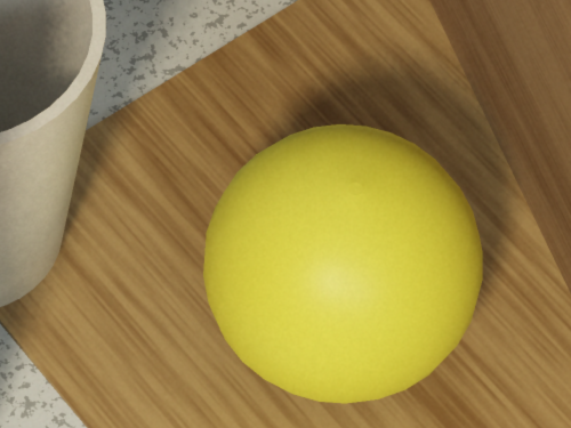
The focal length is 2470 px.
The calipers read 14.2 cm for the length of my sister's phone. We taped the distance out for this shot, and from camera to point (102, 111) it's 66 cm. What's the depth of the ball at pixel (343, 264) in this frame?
56.4 cm
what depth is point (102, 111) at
66 cm
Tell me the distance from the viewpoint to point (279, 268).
56.8 cm
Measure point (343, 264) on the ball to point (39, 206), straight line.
7.5 cm
